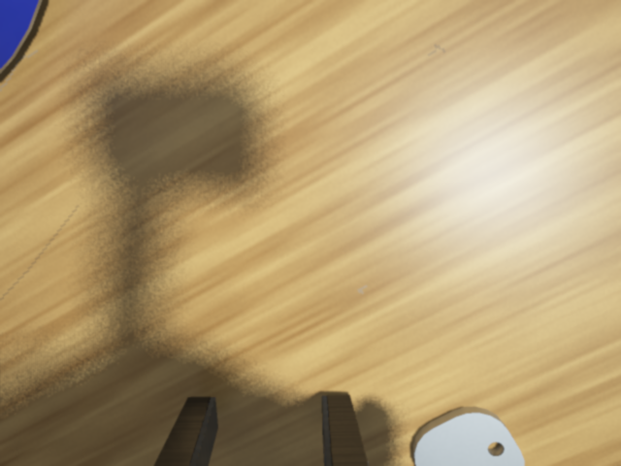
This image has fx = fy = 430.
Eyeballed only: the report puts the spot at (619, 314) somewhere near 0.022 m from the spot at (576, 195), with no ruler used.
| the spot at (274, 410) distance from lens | 0.113 m |
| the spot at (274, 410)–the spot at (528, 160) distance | 0.087 m |
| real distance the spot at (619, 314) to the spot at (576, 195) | 0.03 m |
